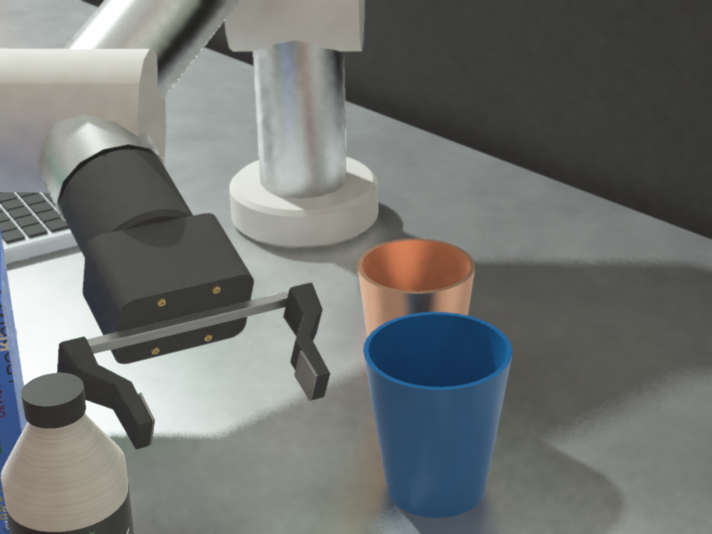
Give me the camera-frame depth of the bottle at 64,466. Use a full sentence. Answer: Relative to the camera, the bottle at 64,466 sits at a depth of 27in.
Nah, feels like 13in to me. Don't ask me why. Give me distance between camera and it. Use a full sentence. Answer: The range from the camera to the bottle at 64,466 is 27in.
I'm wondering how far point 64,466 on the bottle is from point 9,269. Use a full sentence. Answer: As the crow flies, point 64,466 on the bottle to point 9,269 is 18.8in.
